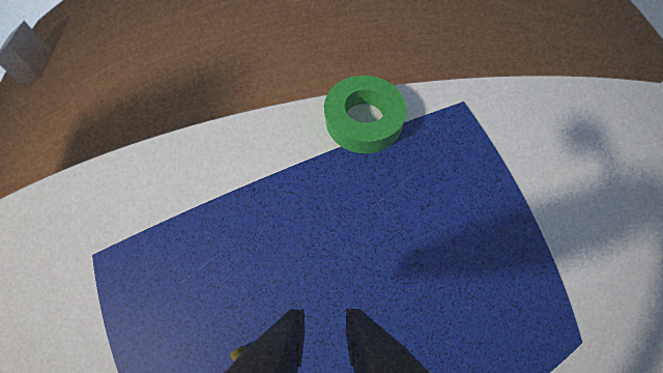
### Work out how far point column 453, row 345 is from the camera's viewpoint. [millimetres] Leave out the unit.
163

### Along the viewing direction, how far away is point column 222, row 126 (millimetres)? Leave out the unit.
237

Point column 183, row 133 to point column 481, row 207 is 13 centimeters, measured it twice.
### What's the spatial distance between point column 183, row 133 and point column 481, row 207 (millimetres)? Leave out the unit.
130

